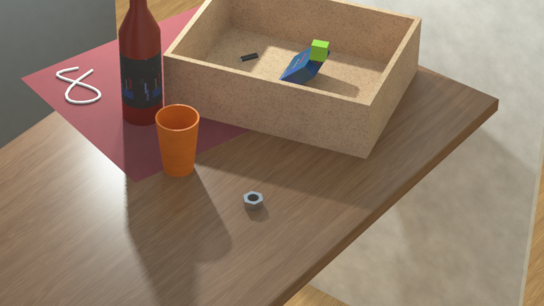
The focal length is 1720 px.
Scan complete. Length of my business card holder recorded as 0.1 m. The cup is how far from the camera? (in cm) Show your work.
True span ≈ 6.6 cm
Endpoints: (159, 140), (196, 140)
Span in the image = 196 − 159 = 37 px
Depth = focal length × true span / span in the image = 1720 × 6.6 / 37 = 306.8 cm
